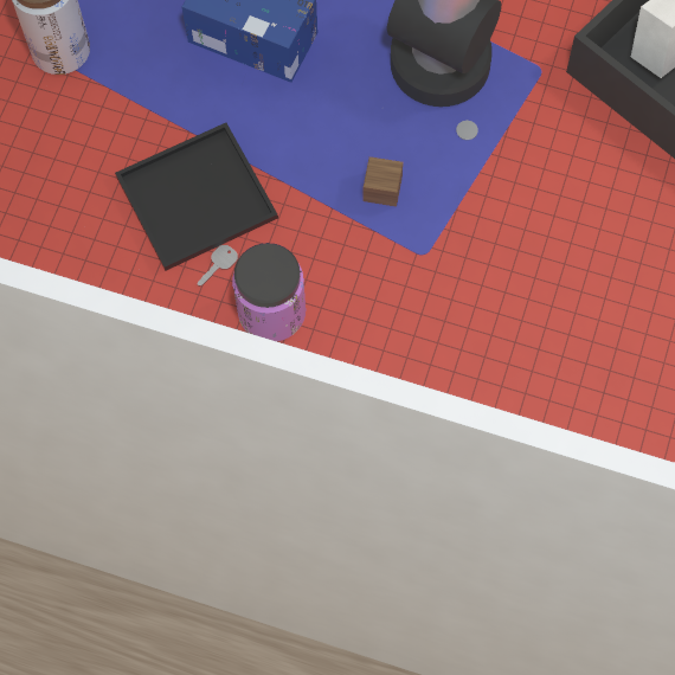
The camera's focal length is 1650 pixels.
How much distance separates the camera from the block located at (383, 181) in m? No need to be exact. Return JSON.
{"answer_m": 1.7}
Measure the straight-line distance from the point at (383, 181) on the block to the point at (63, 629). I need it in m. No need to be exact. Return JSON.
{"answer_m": 0.9}
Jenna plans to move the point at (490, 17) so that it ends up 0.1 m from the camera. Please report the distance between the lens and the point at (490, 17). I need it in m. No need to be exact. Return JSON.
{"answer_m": 1.7}
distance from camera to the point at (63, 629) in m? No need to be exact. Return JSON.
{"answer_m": 2.3}
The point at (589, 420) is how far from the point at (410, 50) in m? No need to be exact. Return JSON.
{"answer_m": 0.4}
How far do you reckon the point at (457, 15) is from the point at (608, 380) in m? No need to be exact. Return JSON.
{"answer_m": 0.4}
